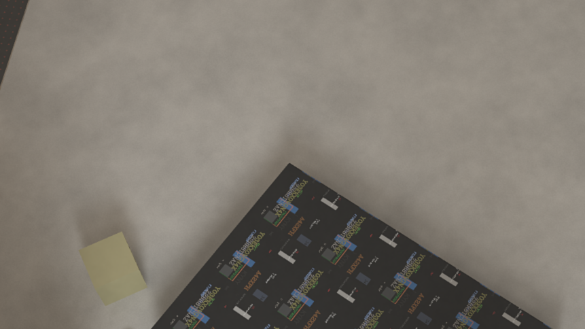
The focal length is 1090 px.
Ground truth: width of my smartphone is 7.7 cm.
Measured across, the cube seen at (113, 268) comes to 3.4 cm.
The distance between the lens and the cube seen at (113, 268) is 76 cm.
